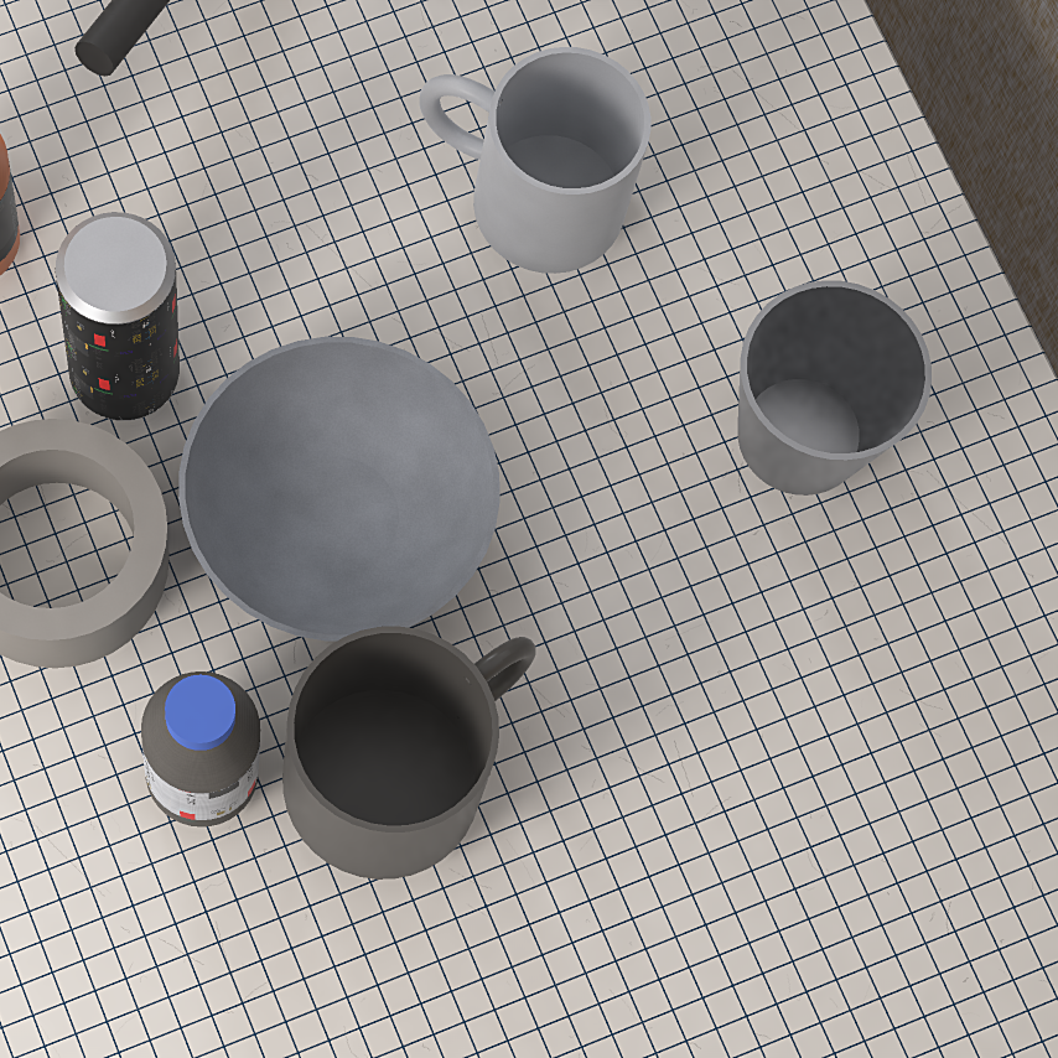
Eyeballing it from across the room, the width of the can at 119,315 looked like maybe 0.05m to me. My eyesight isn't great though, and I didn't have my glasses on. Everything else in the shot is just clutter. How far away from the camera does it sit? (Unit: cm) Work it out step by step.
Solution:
Actual size ≈ 5.1 cm
Edge pixels: (62, 320), (176, 312)
Size in the image = √((176 − 62)² + (320 − 312)²) = 114 px
Focal length ≈ 3090 px
Distance from the camera = focal length × actual size ÷ size in the image = 3090 × 5.1 ÷ 114 = 138.2 cm
